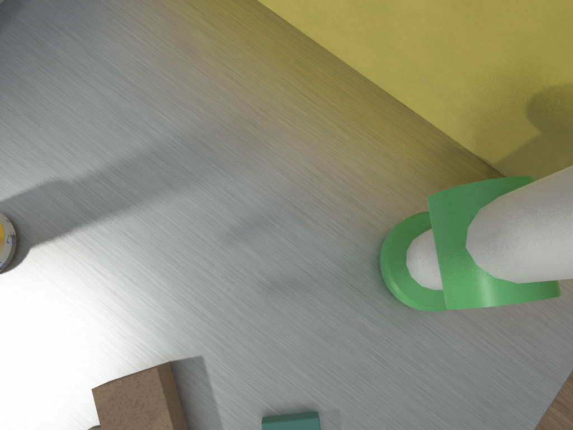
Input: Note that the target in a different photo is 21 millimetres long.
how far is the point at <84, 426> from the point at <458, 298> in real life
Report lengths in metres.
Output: 0.44 meters
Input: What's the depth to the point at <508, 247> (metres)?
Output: 0.336 meters
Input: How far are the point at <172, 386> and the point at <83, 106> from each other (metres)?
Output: 0.359 meters
